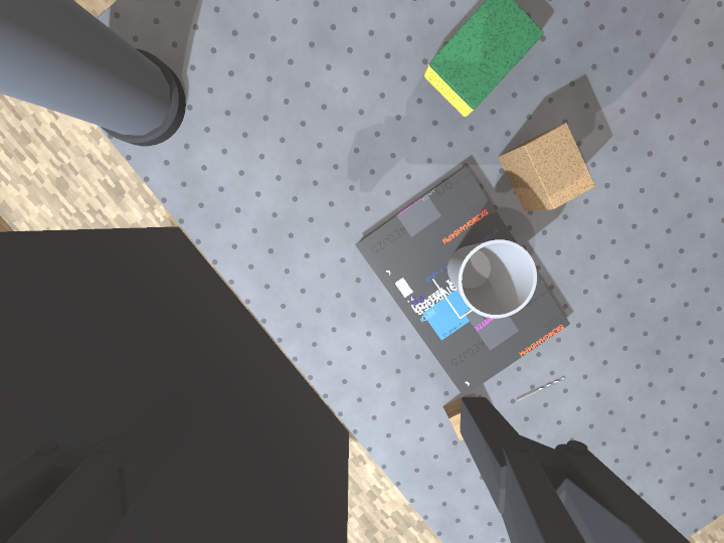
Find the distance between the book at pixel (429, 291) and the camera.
16.7 inches
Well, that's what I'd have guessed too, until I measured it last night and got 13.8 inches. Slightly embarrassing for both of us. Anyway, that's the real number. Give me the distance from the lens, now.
13.8 inches
